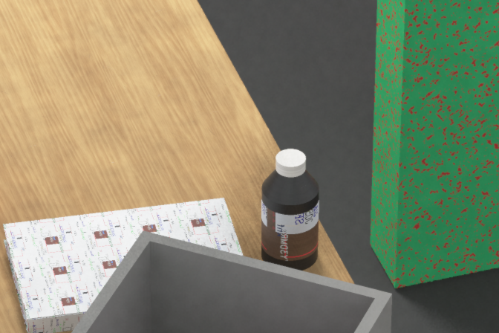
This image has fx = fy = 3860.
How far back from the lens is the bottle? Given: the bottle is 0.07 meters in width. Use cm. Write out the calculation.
Actual size ≈ 7.0 cm (as stated)
Edges: (261, 209), (318, 209)
Size in the image = 318 − 261 = 57 px
Distance = focal length × actual size ÷ size in the image = 3860 × 7.0 ÷ 57 = 474.0 cm
